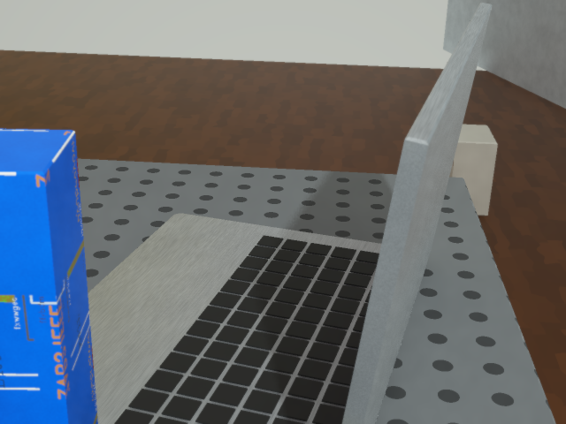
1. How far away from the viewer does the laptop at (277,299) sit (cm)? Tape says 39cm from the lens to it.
39cm
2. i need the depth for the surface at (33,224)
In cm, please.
19cm
